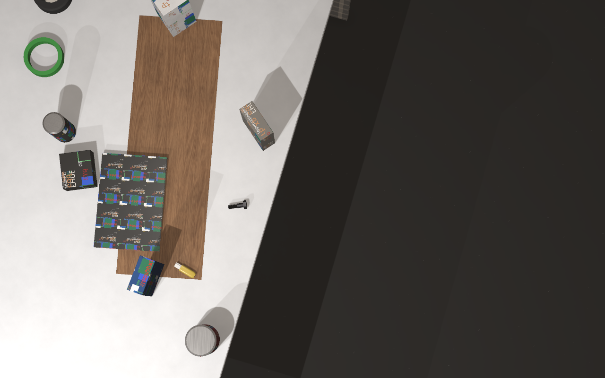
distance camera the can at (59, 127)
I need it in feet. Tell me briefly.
Approximately 8.4 feet.

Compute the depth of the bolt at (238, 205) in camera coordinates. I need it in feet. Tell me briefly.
Close to 8.7 feet.

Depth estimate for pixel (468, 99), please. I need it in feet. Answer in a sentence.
The camera is 12 feet from pixel (468, 99).

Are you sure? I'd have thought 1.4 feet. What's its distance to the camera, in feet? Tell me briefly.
Approximately 12 feet.

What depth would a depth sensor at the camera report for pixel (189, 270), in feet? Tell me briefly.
8.6 feet, roughly.

